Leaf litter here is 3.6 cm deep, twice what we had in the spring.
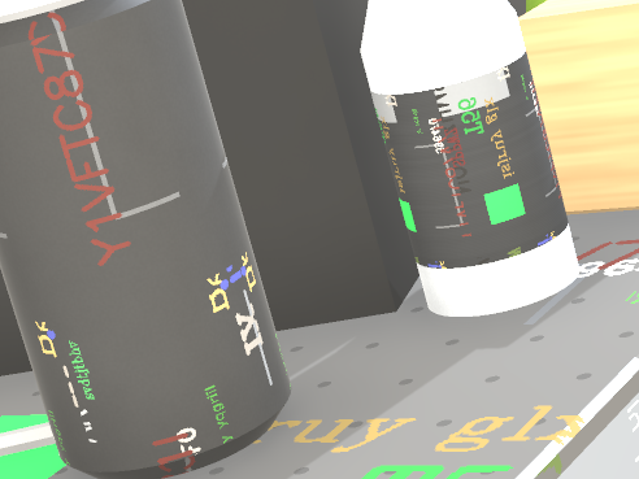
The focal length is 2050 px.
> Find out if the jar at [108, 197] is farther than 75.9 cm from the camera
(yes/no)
no
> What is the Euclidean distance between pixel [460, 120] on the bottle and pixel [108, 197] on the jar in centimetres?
Roughly 11.5 cm.
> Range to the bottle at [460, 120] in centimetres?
It's roughly 56.8 cm from the lens.
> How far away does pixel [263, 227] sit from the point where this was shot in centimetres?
It's 61.2 cm away.
